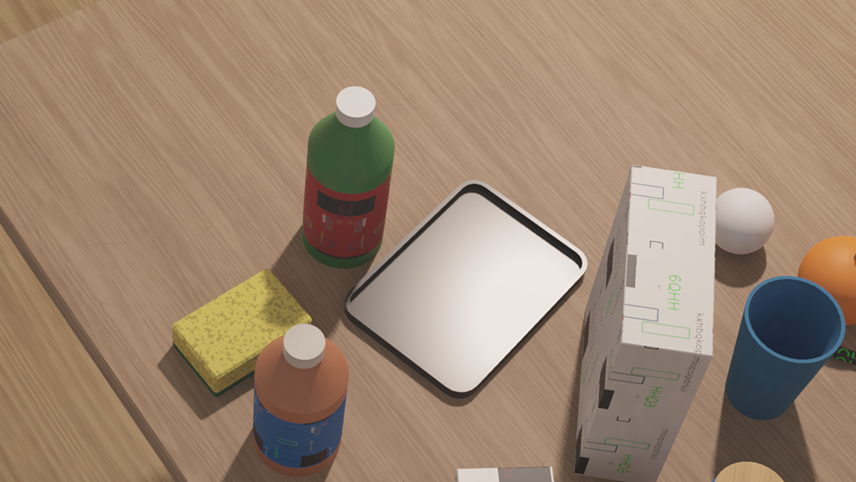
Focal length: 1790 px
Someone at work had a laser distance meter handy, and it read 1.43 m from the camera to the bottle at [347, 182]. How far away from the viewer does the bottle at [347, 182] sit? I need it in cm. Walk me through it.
Distance from the camera ≈ 143.0 cm (as stated)
Answer: 143.0 cm
